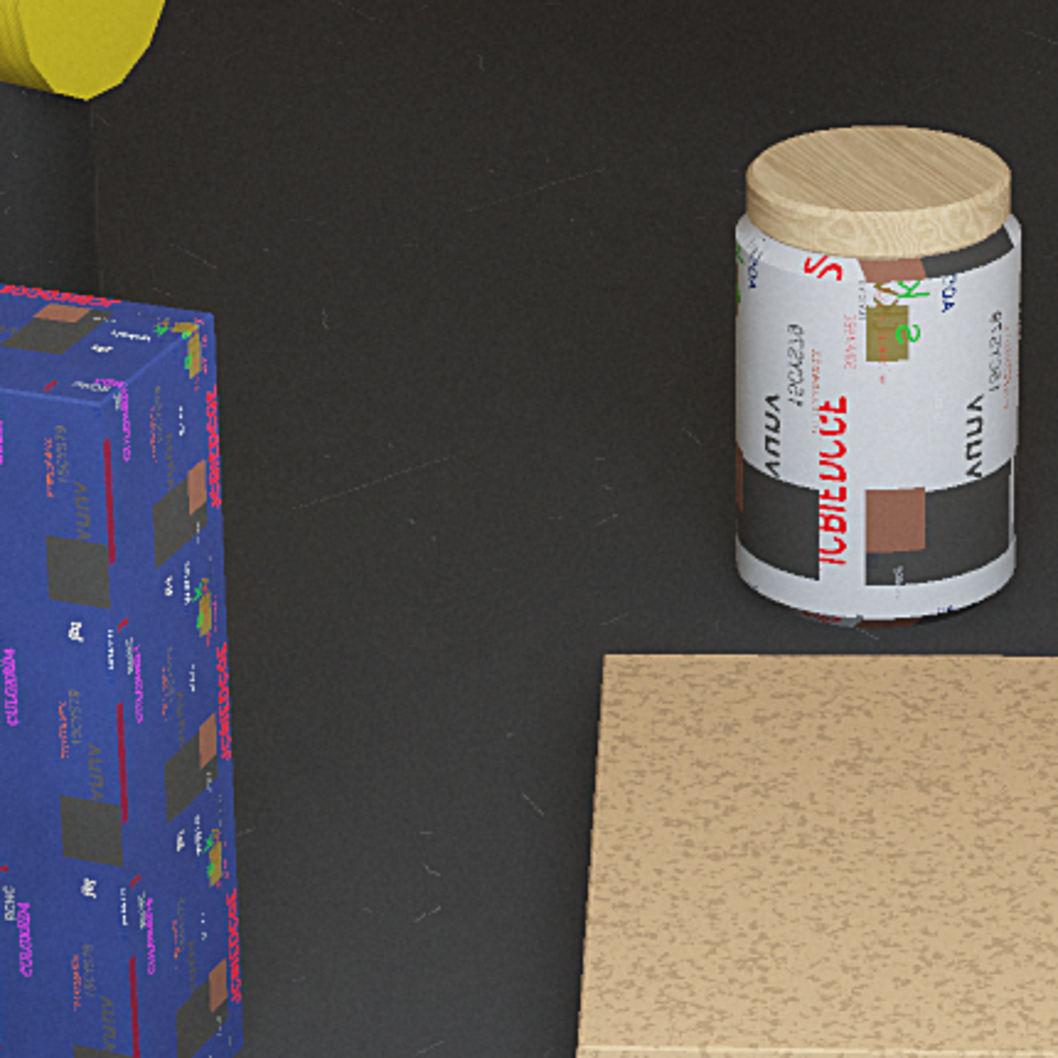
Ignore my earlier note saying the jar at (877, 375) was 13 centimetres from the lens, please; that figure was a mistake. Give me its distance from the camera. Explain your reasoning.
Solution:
Actual span ≈ 8.3 cm
Opposite edges: (736, 376), (1017, 376)
Apparent span = 1017 - 736 = 281 px
Focal length ≈ 5730 px
Distance = focal length · actual span / apparent span = 5730 · 8.3 / 281 = 169.2 cm
